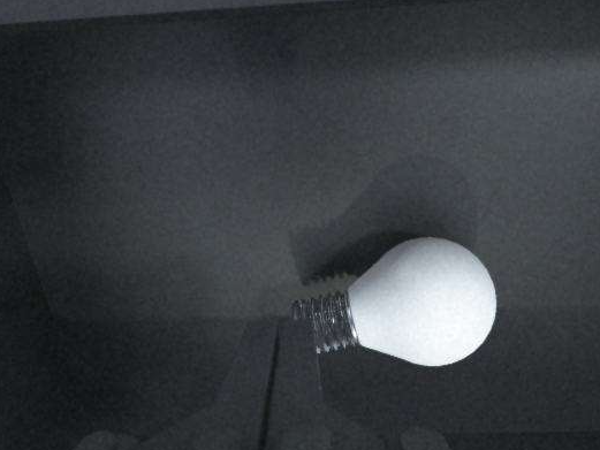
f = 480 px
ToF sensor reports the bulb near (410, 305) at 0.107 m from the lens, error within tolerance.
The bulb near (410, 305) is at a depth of 0.107 m.
